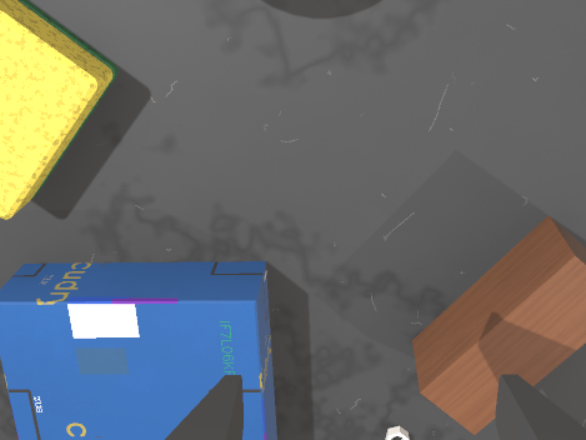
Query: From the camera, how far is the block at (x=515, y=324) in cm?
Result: 27 cm
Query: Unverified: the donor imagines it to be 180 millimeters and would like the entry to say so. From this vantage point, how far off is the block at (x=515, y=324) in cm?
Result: 27 cm
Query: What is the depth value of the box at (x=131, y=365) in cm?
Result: 29.2 cm
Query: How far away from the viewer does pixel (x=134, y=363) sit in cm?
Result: 29.2 cm
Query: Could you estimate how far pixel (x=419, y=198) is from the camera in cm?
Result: 29.3 cm
